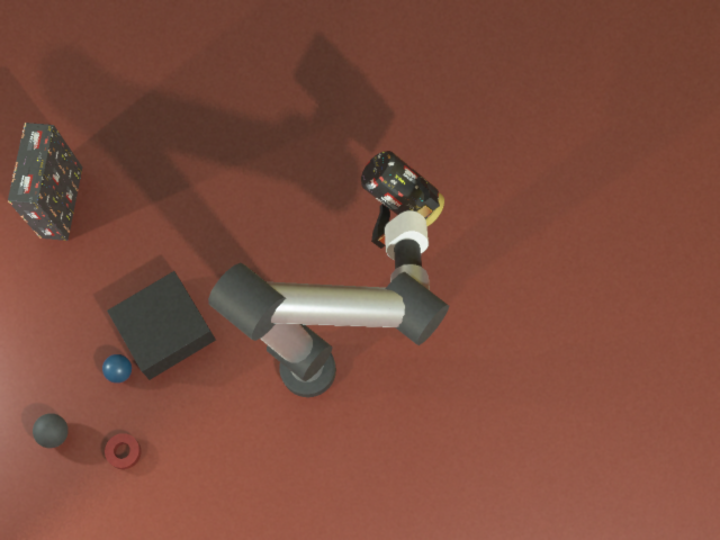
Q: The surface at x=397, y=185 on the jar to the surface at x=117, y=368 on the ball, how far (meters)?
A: ~0.68 metres.
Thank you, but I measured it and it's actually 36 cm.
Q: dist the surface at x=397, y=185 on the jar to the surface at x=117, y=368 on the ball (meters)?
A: 0.36 metres.
